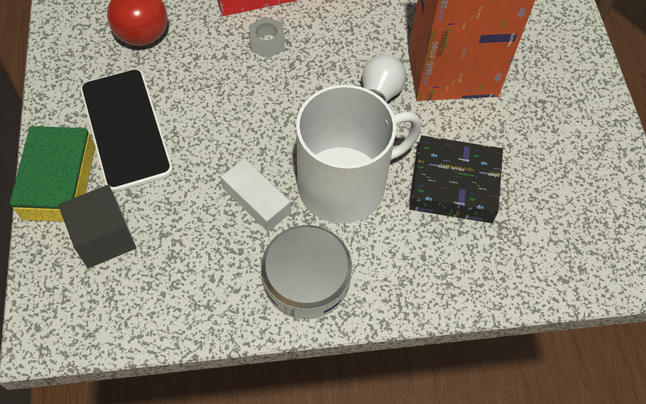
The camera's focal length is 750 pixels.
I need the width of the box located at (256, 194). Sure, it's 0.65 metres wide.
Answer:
0.65 metres can't be right. It looks like about 0.037 metres.
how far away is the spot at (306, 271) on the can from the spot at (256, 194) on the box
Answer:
0.1 metres.
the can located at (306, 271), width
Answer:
0.083 metres.
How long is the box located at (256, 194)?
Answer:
0.074 metres.
